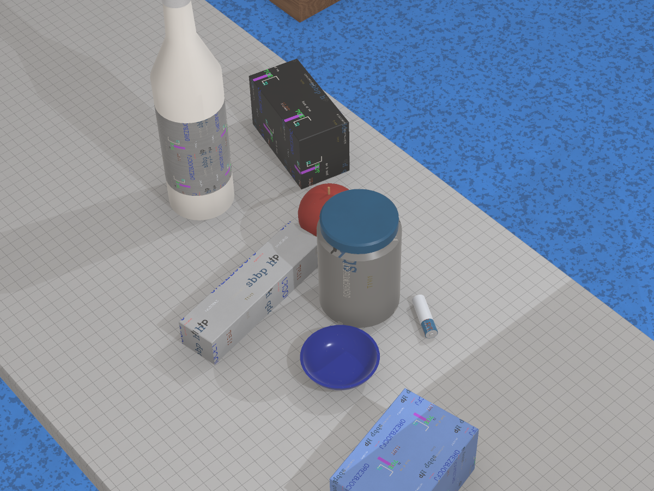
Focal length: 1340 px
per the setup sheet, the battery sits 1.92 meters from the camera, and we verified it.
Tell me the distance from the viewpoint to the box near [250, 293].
The camera is 1.91 meters from the box near [250, 293].
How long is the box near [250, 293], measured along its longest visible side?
0.25 meters end to end.
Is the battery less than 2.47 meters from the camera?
Yes.
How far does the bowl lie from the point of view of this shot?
Depth: 1.89 meters.
